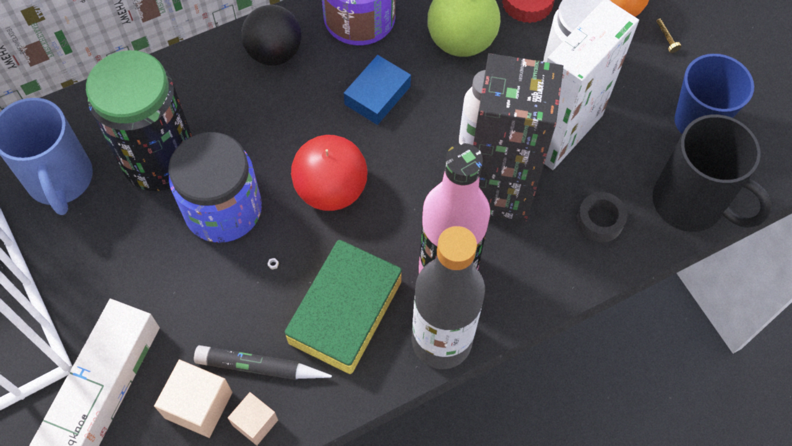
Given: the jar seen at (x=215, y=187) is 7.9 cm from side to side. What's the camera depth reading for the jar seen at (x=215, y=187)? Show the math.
Physical span ≈ 7.9 cm (given)
Edge pixels: (177, 203), (253, 170)
Span in the image = √((253 − 177)² + (203 − 170)²) = 83 px
Focal length ≈ 940 px
Depth = focal length × physical span ÷ span in the image = 940 × 7.9 ÷ 83 = 89.5 cm
